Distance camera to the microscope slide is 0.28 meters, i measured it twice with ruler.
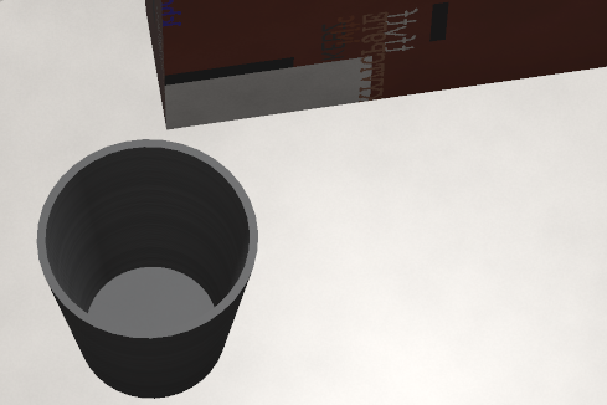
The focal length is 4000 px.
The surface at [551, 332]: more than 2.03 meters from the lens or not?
Nope
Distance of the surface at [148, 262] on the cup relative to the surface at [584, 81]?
0.18 meters
